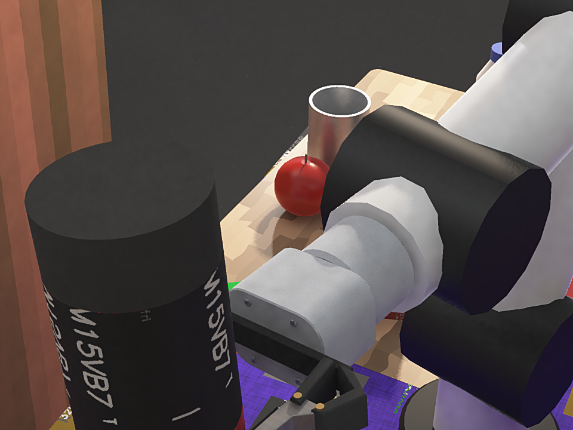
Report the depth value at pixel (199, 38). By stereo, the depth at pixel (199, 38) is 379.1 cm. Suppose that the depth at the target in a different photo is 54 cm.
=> The depth is 379.1 cm.
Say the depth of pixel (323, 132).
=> 155.2 cm.
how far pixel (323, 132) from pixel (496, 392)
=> Straight line: 56.5 cm.
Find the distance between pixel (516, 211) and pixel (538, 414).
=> 28.5 cm
